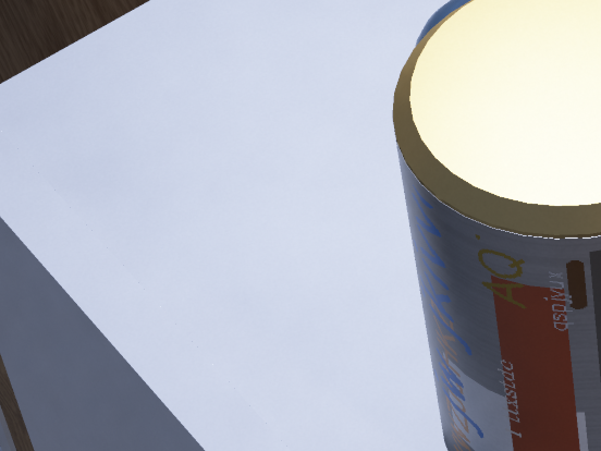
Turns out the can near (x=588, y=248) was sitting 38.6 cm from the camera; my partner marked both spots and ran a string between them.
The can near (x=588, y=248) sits 38.6 cm from the camera.
